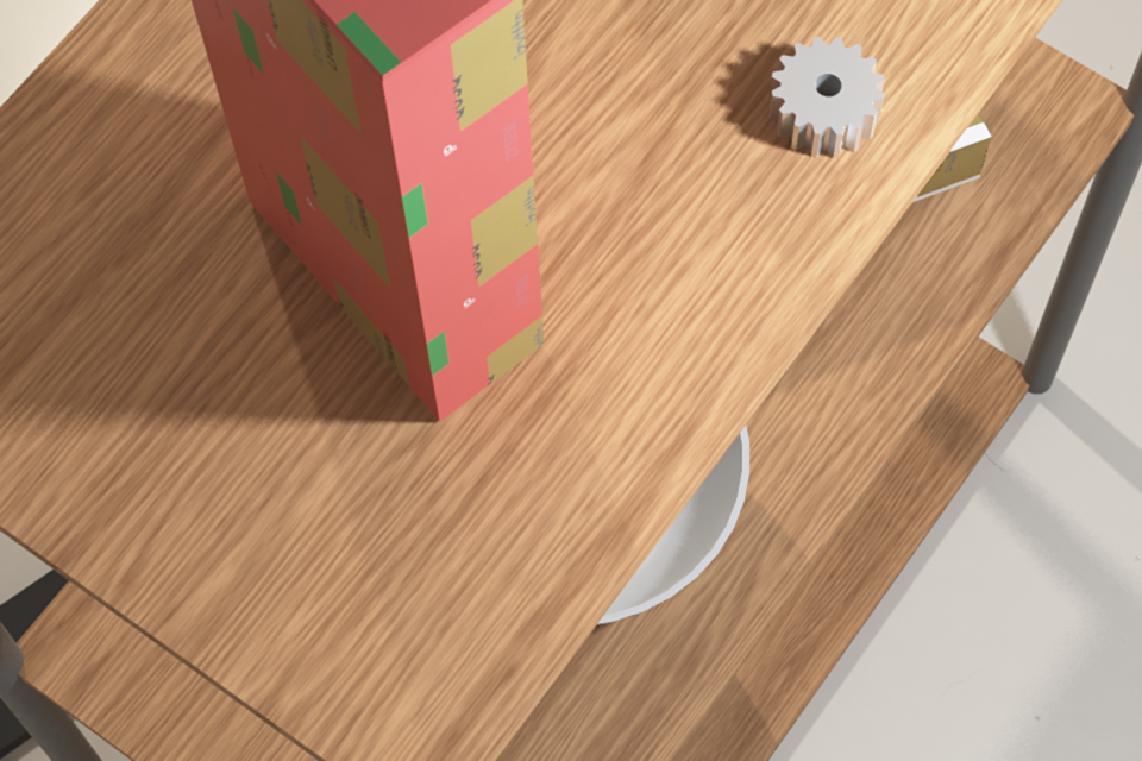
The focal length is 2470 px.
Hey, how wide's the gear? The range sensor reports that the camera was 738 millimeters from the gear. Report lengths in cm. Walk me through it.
Depth ~ 73.8 cm (given)
Edge pixels: (770, 97), (883, 97)
Span in pixels = 883 - 770 = 113 px
Physical span = depth * span in pixels / focal length = 73.8 * 113 / 2470 = 3.4 cm
